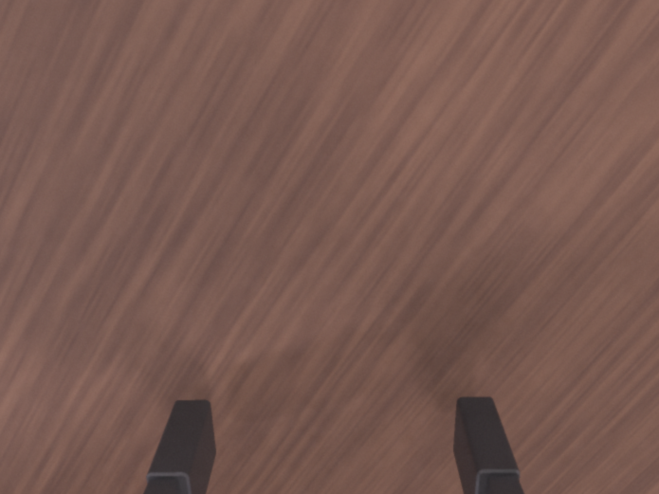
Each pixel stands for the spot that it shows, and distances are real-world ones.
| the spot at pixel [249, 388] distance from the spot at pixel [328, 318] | 3.2 centimeters |
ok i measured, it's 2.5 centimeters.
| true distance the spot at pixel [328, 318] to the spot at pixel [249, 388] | 2.5 centimeters |
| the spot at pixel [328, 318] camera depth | 13.3 centimeters |
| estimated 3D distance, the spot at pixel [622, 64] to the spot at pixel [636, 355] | 6.4 centimeters |
